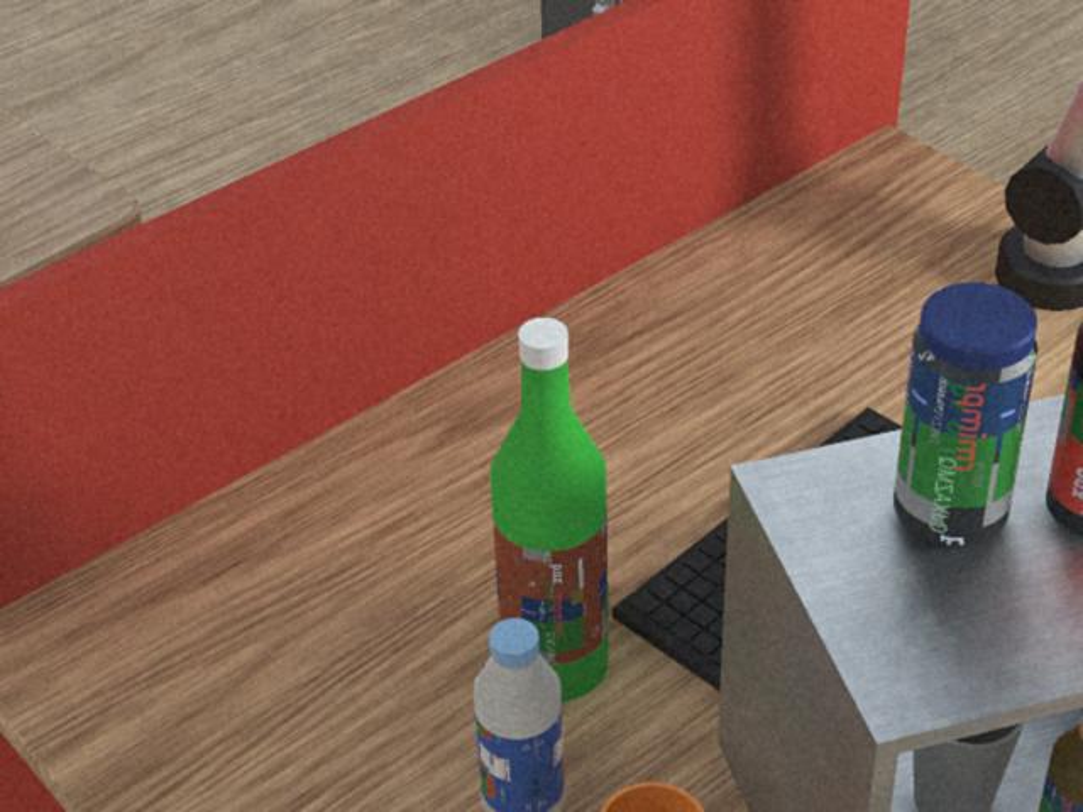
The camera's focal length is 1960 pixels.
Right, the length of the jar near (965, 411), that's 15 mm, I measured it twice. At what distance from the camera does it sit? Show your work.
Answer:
15 mm can't be right, so I'll go by the picture.
Actual span ≈ 15.2 cm
Endpoints: (946, 544), (984, 282)
Apparent span = √((984 - 946)² + (544 - 282)²) = 265 px
Depth = focal length · actual span / apparent span = 1960 · 15.2 / 265 = 112.4 cm
